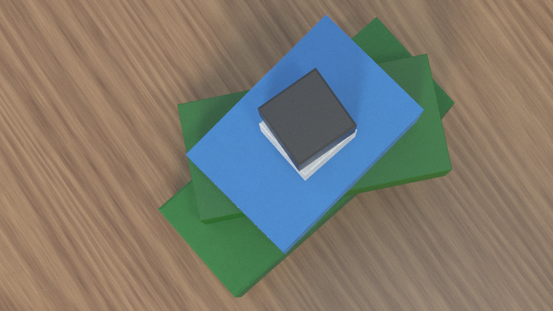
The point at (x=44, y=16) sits 84.8 centimeters from the camera.
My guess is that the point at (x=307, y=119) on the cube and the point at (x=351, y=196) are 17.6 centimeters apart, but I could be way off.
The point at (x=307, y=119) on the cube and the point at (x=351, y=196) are 17.5 centimeters apart.
